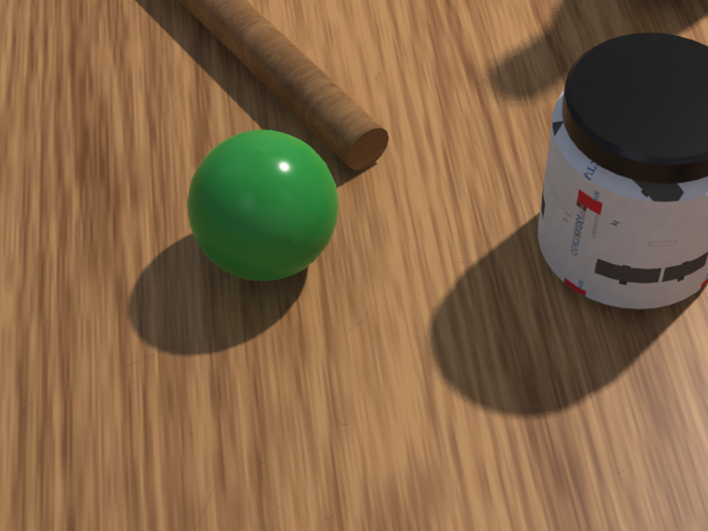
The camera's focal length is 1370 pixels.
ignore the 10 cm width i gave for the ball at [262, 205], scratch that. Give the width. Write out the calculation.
Depth ~ 59.2 cm
Endpoints: (187, 205), (338, 205)
Size in the image = 338 - 187 = 151 px
Physical size = depth * size in the image / focal length = 59.2 * 151 / 1370 = 6.5 cm
